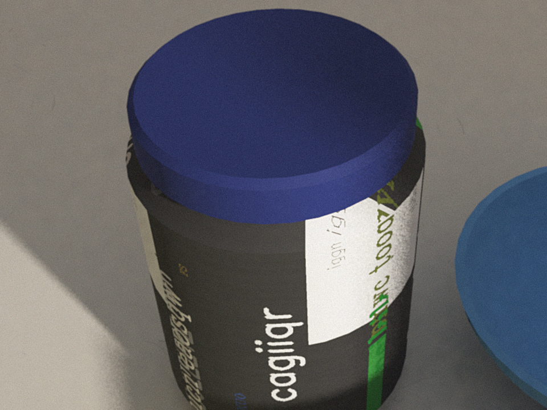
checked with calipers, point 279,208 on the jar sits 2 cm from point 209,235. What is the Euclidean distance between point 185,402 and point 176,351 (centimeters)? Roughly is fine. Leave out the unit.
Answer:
3
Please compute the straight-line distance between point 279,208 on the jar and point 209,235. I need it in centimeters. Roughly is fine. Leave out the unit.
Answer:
2
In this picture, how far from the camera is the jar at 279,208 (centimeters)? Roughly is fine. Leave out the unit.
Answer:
20
